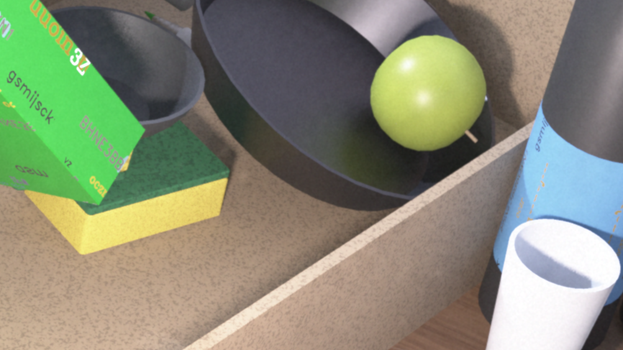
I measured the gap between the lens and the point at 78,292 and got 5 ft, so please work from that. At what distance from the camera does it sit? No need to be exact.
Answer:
5 ft
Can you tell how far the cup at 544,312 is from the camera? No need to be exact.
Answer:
5 ft
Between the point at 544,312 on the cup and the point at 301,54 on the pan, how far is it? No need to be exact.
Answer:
1 ft
